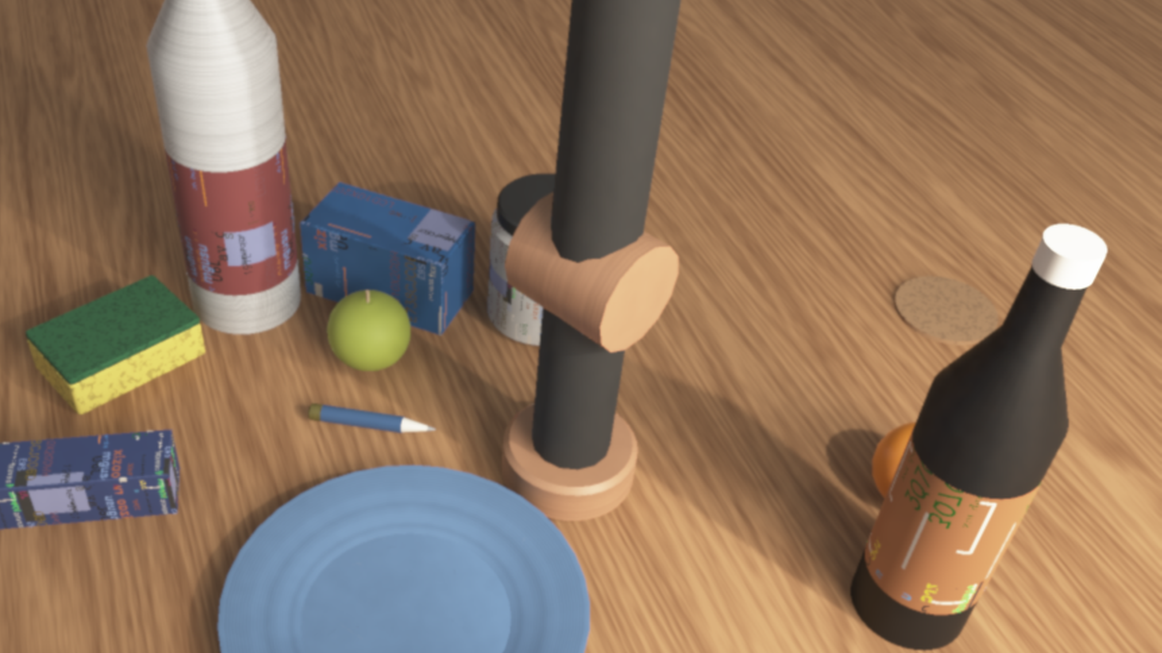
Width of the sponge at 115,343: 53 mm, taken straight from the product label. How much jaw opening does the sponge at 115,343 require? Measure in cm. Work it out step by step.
Actual span ~ 5.3 cm (as stated)
Answer: 5.3 cm
